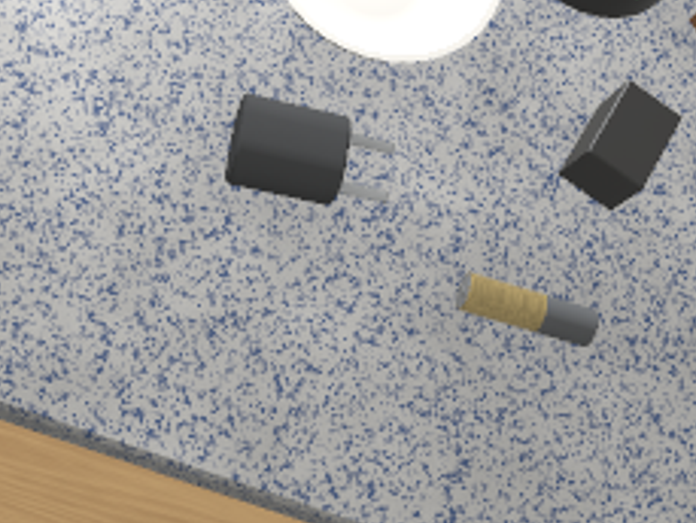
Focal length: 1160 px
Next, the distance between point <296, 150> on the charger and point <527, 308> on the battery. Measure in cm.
Around 10 centimetres.
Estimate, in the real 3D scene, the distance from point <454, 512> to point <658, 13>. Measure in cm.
The distance is about 22.5 centimetres.
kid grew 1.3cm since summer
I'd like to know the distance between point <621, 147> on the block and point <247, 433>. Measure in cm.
About 17.1 centimetres apart.
